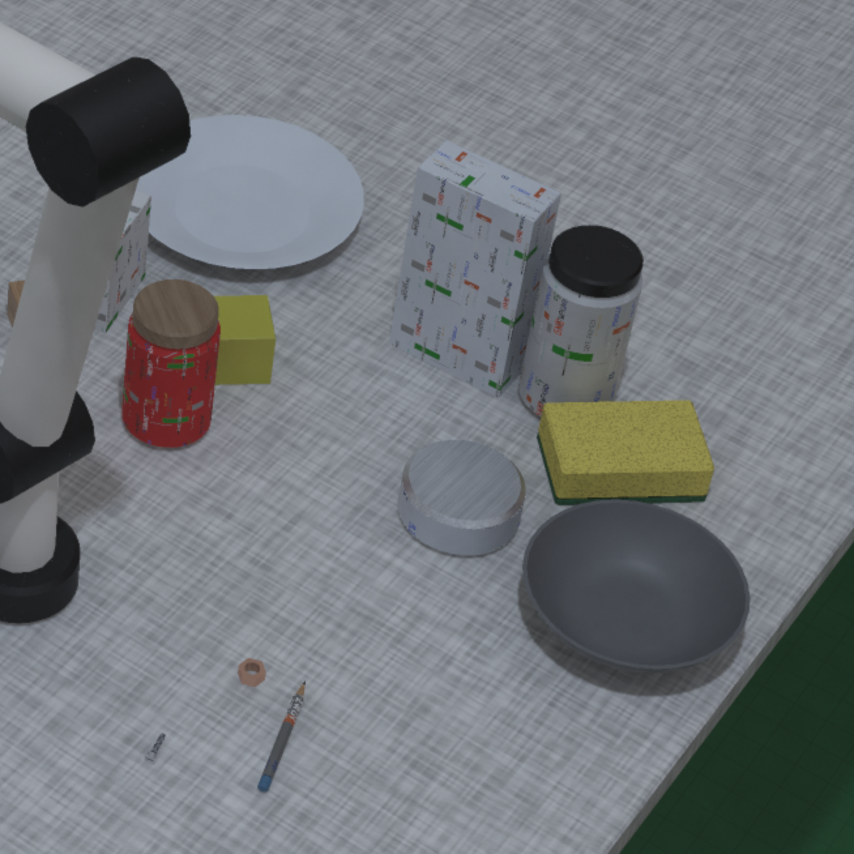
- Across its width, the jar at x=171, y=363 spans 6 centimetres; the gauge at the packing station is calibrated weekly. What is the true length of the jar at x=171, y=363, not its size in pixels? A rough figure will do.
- 12 centimetres
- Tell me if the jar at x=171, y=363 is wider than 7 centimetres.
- No
